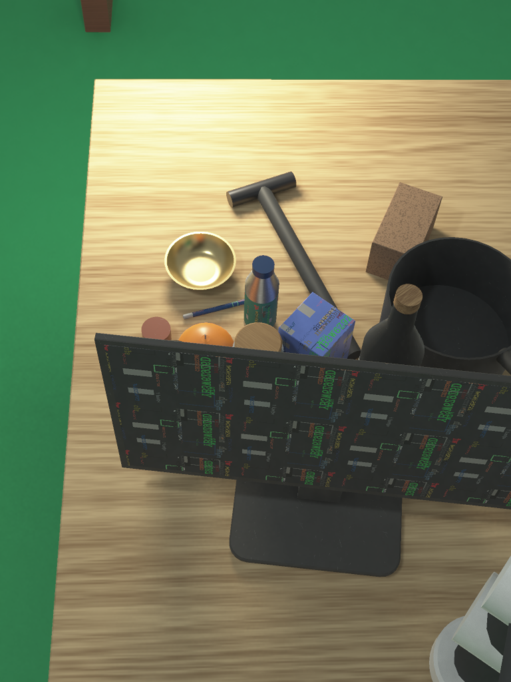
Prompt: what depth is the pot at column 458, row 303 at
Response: It's about 144.8 cm away.

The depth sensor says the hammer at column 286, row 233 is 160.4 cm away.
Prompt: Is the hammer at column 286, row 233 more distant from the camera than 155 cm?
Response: yep

